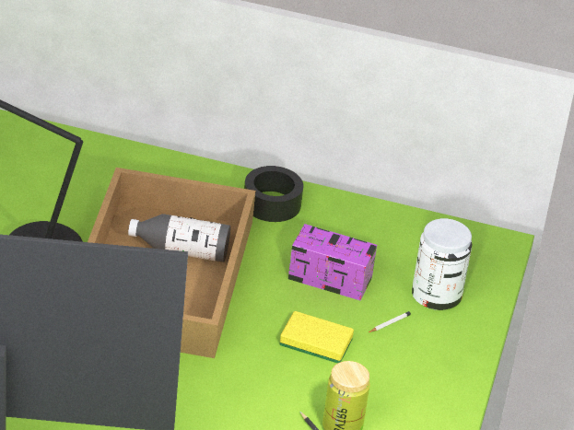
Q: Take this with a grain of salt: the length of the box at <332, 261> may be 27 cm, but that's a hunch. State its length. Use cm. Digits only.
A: 14
